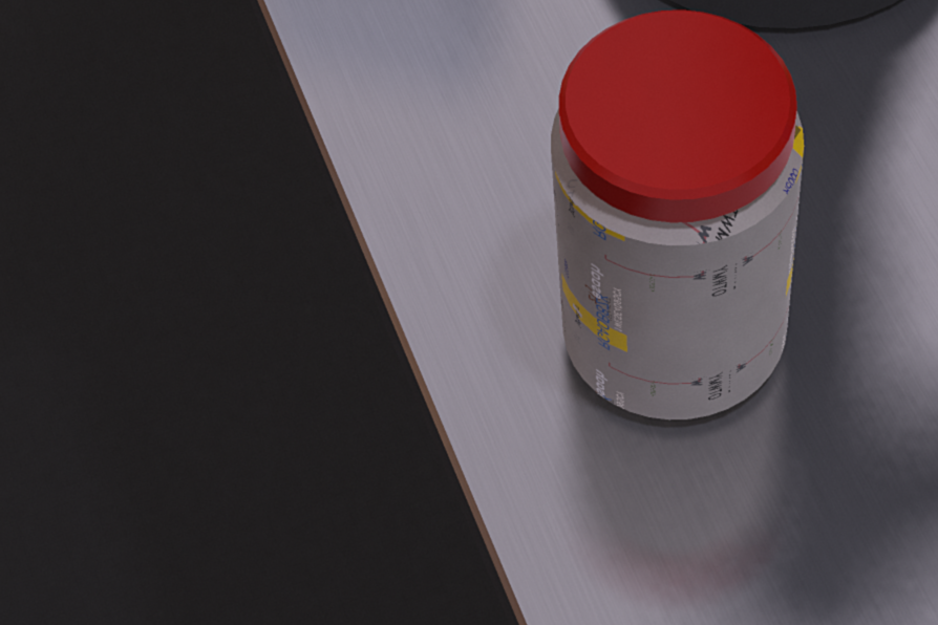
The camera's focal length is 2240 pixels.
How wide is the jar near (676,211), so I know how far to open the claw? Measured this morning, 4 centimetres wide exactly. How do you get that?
True size = 4.0 cm (given)
Answer: 4.0 cm
